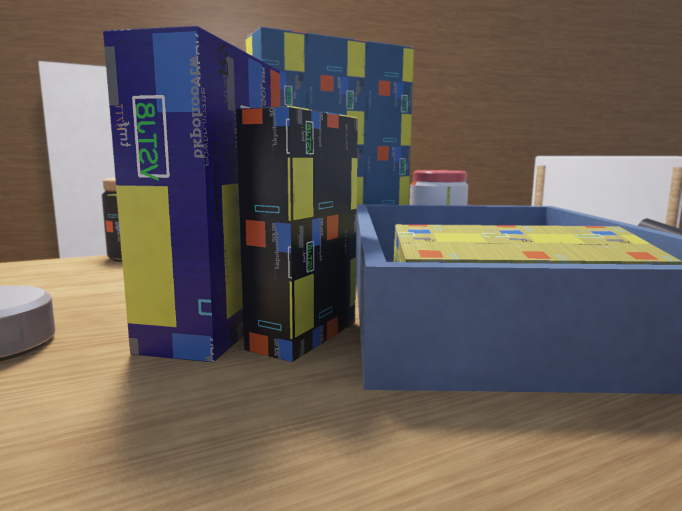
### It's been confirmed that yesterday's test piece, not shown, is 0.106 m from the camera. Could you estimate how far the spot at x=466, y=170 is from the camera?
3.671 m.

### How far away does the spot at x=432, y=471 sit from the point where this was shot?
0.213 m.

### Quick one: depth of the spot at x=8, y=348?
0.323 m.

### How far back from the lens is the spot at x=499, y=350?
0.282 m.

